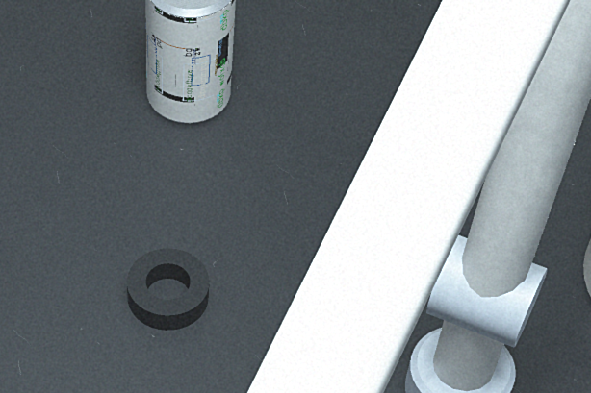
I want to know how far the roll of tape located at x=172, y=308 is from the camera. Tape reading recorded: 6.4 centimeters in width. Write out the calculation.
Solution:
Real size ~ 6.4 cm, as given
Opposite edges: (127, 289), (208, 289)
Size in the image = 208 - 127 = 81 px
Focal length ~ 1580 px
Depth = focal length * real size / size in the image = 1580 * 6.4 / 81 = 124.8 cm
